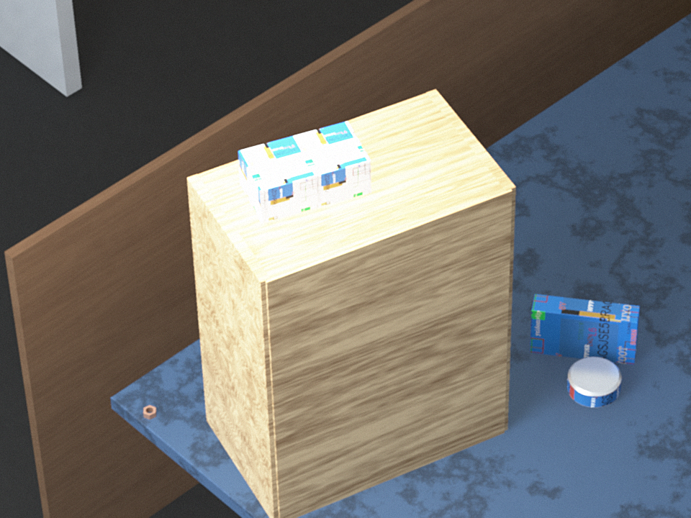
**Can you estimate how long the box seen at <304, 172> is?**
0.6ft

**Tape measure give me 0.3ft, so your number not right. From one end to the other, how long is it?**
0.3ft

